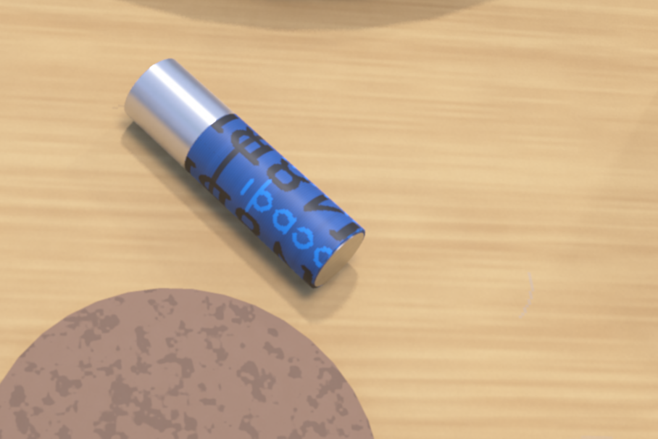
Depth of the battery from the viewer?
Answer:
About 30.9 centimeters
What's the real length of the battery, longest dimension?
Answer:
About 6.6 centimeters
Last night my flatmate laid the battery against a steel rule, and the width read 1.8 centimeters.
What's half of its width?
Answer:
0.9 centimeters
